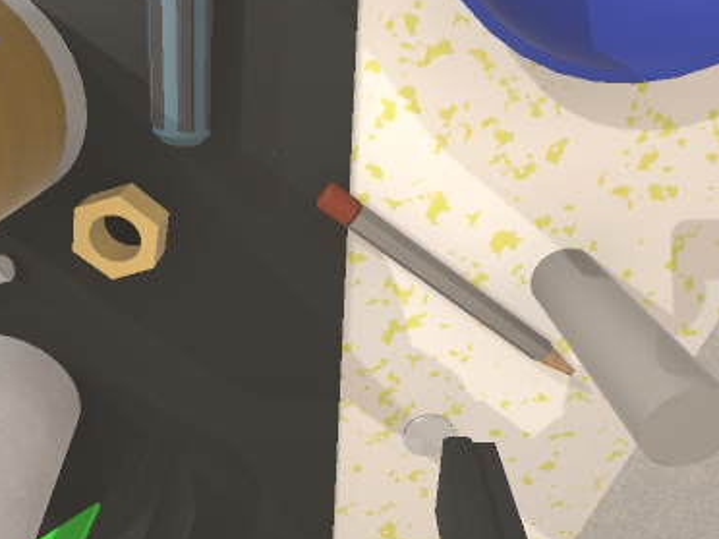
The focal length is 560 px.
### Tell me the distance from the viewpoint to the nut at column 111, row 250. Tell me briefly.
Looks like 18.6 cm.

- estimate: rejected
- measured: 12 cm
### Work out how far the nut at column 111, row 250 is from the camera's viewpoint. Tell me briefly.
The camera is 12 cm from the nut at column 111, row 250.

